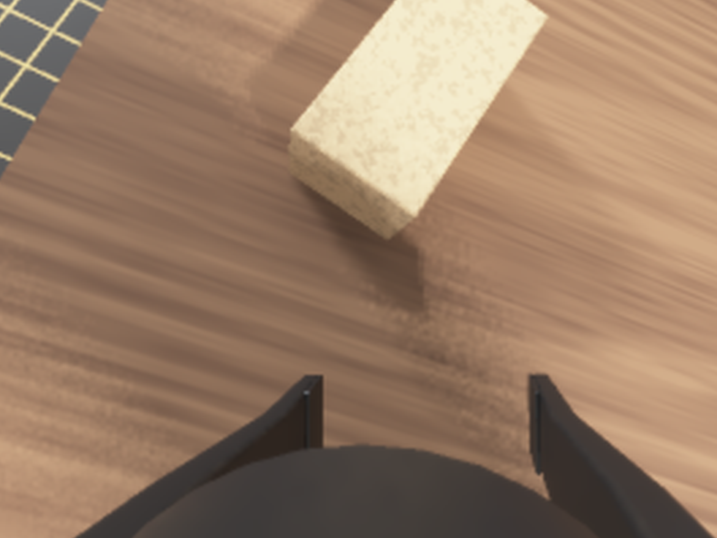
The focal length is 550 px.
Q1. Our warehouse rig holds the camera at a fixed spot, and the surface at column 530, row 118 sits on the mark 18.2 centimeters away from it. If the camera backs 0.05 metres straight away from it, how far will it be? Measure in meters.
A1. 0.232 metres

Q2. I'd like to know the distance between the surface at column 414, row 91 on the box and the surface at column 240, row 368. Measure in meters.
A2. 0.09 metres

